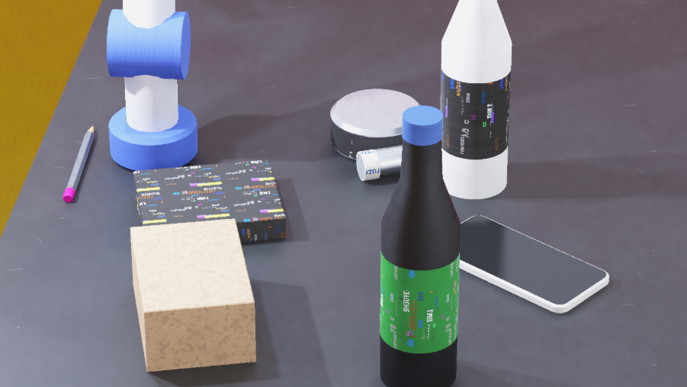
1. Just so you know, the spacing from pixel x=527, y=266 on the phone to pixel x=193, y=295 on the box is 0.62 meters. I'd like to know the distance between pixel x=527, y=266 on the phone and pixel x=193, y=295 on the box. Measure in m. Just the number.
0.62
